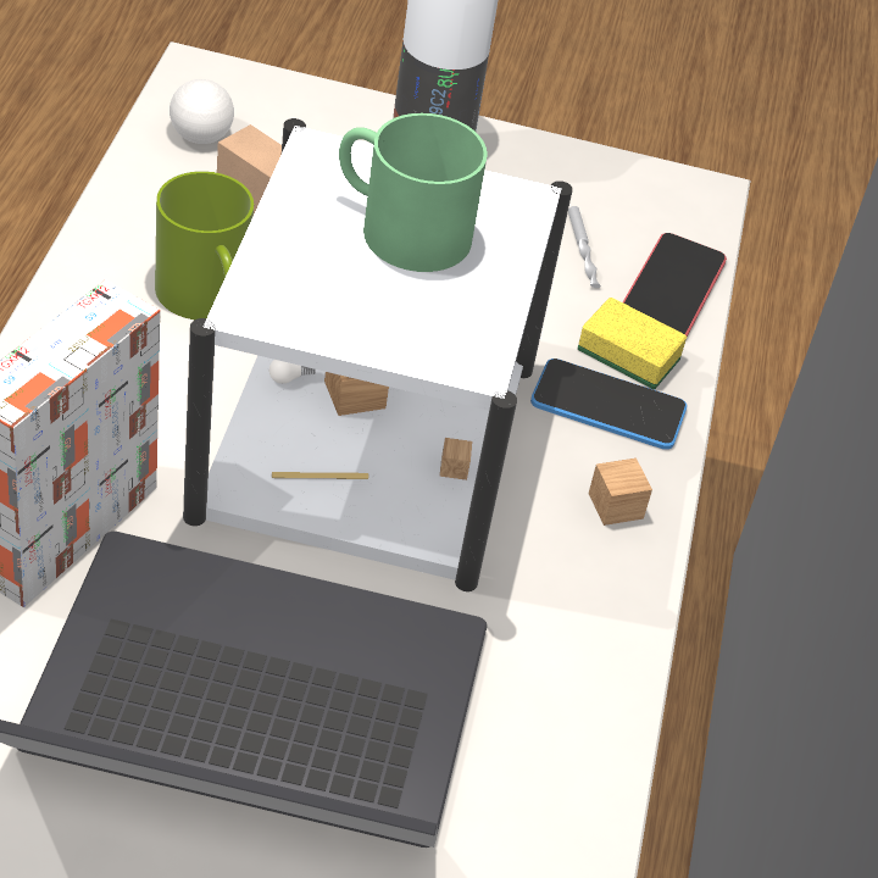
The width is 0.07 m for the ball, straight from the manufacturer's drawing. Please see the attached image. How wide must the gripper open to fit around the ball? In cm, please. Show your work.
Physical span = 7.0 cm (given)
So the width is 7.0 cm.
